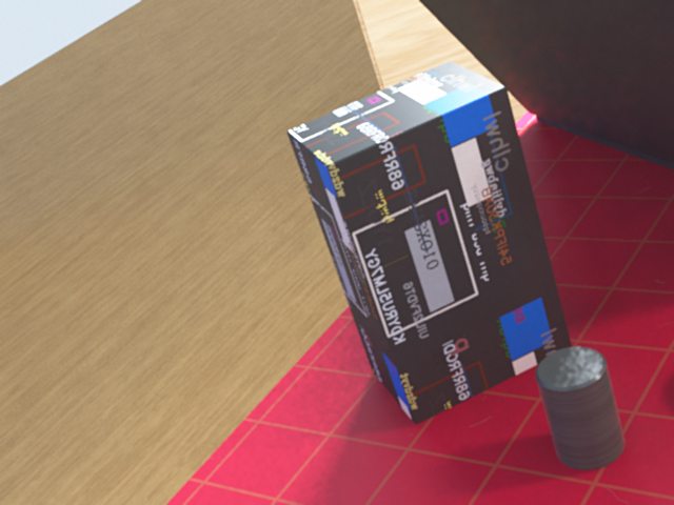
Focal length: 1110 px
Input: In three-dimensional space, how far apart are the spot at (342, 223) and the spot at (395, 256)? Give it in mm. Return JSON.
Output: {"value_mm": 33}
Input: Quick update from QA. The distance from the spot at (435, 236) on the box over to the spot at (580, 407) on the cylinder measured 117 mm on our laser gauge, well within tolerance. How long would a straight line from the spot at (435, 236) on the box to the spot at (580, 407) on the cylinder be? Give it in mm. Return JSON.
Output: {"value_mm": 117}
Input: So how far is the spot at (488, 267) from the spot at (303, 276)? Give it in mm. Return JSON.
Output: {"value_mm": 2053}
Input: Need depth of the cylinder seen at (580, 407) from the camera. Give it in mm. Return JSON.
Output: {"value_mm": 527}
